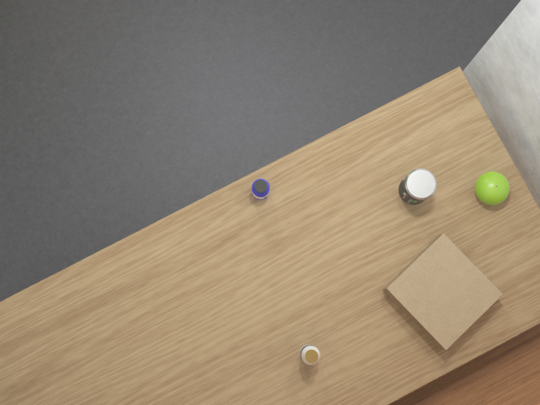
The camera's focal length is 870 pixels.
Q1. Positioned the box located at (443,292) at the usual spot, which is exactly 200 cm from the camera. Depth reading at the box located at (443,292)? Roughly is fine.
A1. 200 cm

